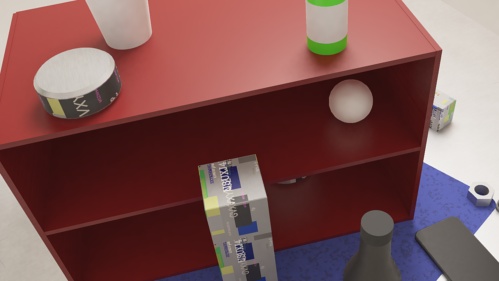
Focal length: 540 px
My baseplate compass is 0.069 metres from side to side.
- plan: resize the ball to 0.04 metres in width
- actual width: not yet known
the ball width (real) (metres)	0.055
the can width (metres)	0.082
